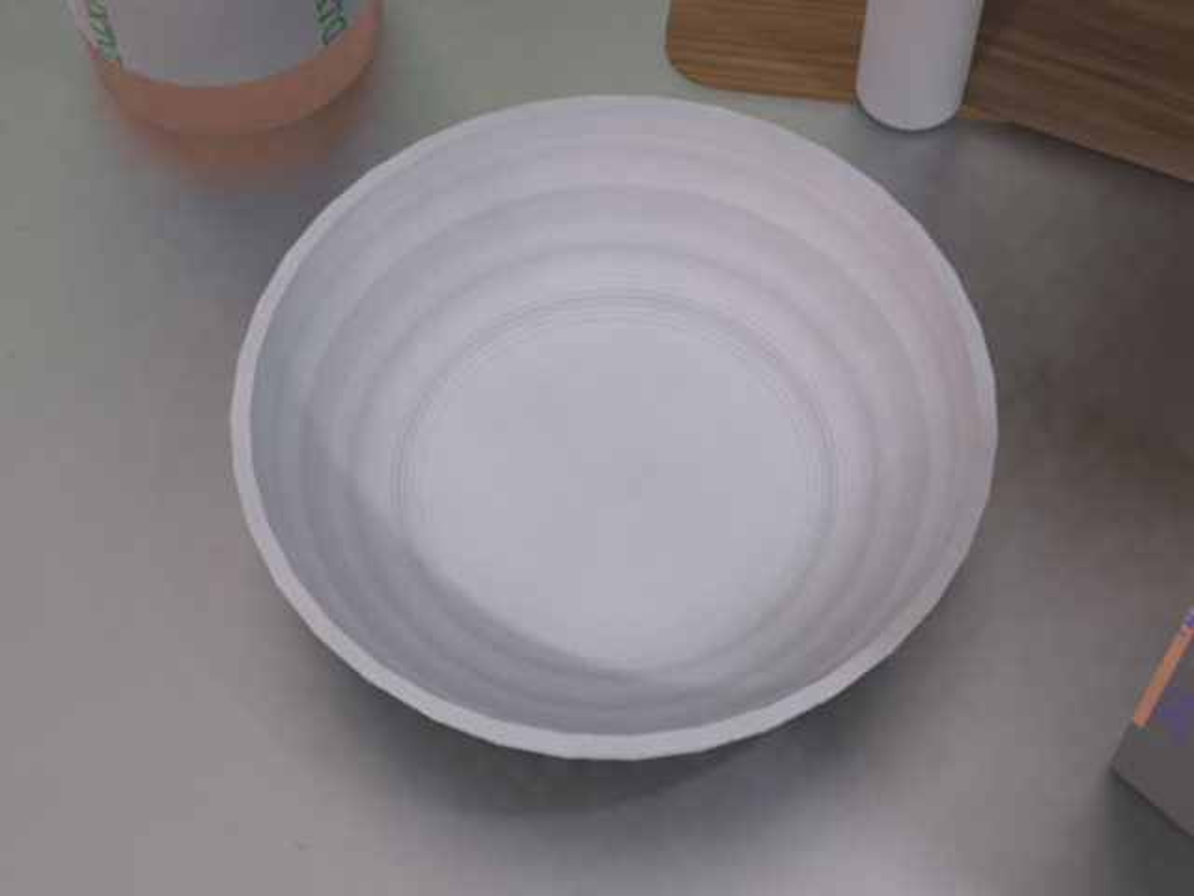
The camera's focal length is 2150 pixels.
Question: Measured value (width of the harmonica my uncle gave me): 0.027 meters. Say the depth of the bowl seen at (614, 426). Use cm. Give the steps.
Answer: Real span ≈ 12.2 cm
Endpoints: (232, 427), (995, 427)
Span in pixels = 995 − 232 = 763 px
Depth = focal length × real span ÷ span in pixels = 2150 × 12.2 ÷ 763 = 34.4 cm
